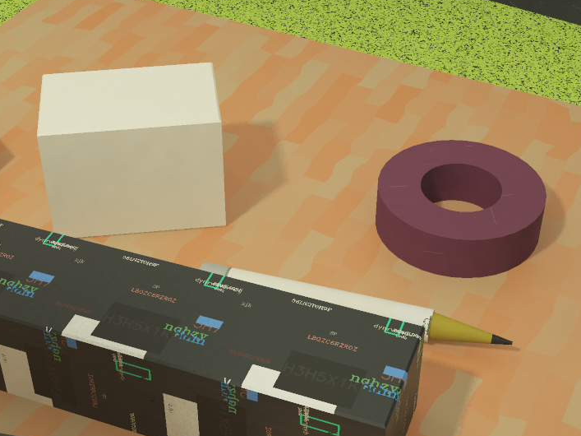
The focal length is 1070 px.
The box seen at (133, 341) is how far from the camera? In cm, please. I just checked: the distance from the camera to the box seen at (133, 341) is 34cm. No need to estimate: it's 34cm.
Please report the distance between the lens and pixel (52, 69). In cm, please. 54.8cm from the camera.
